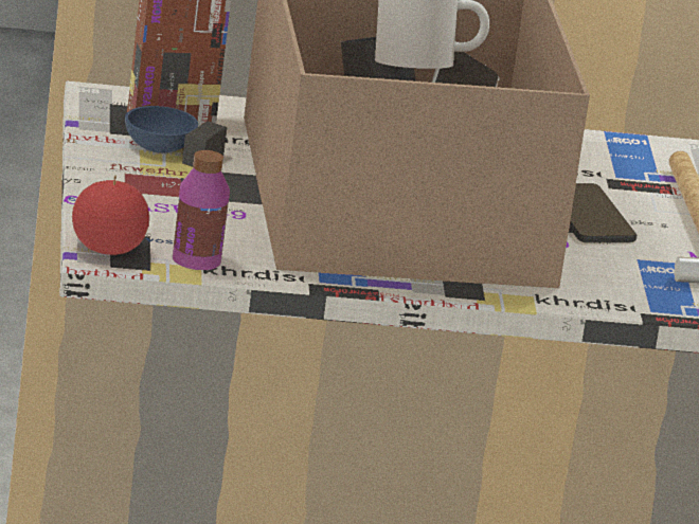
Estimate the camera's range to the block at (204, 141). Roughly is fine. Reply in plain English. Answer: The block at (204, 141) sits about 482 cm away.
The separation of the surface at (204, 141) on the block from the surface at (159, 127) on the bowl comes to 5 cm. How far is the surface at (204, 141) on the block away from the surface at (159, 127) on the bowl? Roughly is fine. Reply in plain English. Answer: I get 5 cm.
